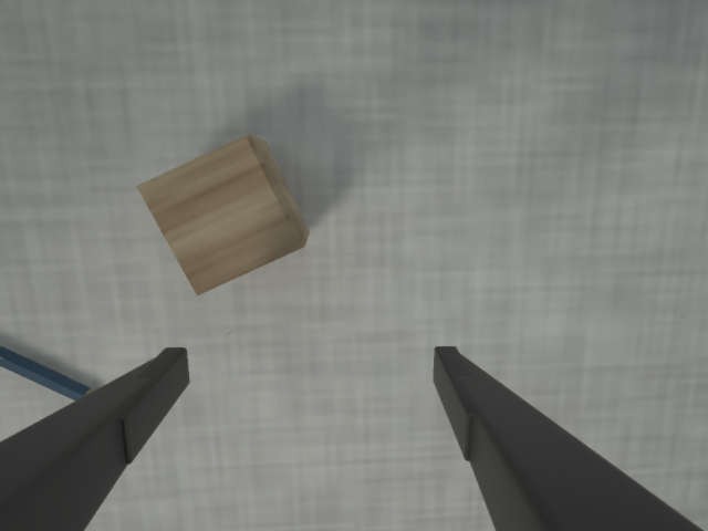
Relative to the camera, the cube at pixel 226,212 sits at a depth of 15.4 cm.
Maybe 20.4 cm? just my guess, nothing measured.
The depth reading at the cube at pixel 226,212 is 15.4 cm.
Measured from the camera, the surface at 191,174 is 15 cm away.
